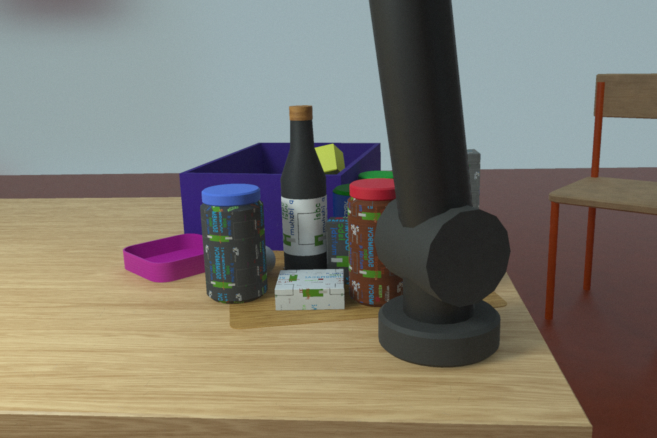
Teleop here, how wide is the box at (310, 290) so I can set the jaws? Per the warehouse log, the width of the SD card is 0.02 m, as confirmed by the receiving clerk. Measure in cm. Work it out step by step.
Distance ≈ 77.1 cm
Edge pixels: (274, 290), (344, 289)
Size in pixels = √((344 − 274)² + (290 − 289)²) = 70 px
Focal length ≈ 660 px
True size = distance × size in pixels / focal length = 77.1 × 70 / 660 = 8.2 cm
